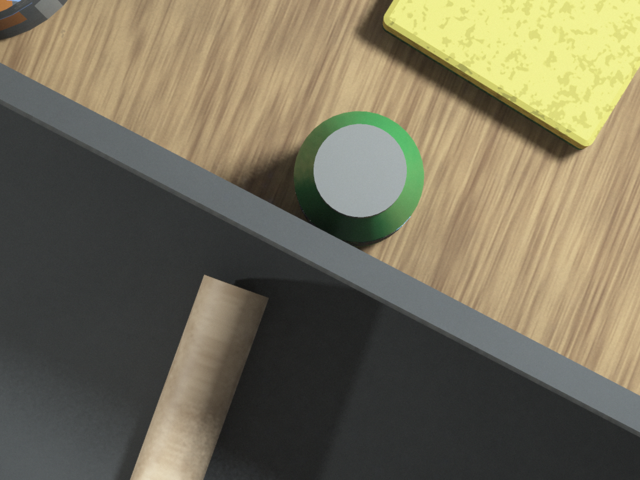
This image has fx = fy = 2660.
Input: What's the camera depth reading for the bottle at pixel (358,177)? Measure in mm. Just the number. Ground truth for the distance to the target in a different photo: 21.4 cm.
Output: 853
